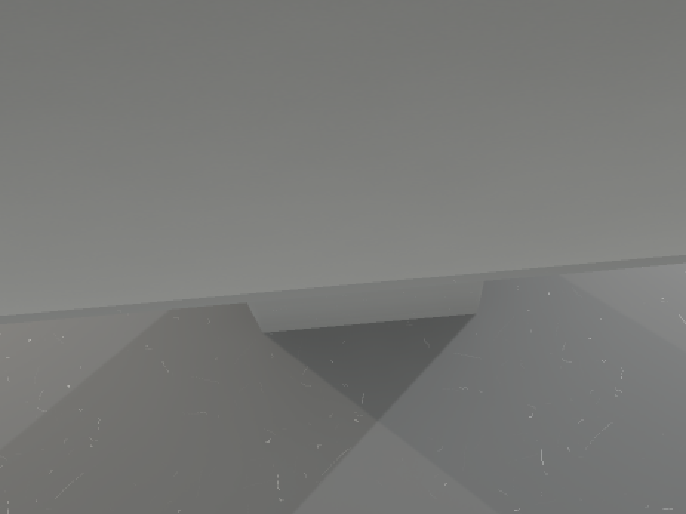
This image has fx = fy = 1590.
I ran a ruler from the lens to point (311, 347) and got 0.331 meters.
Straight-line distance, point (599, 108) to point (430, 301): 0.146 meters.
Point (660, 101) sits 0.17 meters from the camera.
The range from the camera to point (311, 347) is 0.331 meters.
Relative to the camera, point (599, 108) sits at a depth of 0.17 meters.
